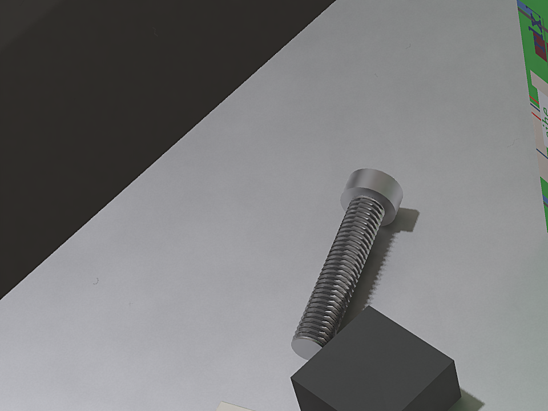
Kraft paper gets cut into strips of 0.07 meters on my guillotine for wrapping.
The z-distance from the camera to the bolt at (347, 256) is 0.75 meters.
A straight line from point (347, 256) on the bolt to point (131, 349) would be 0.1 meters long.
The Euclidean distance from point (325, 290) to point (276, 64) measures 0.16 meters.
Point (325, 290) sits 0.74 meters from the camera.
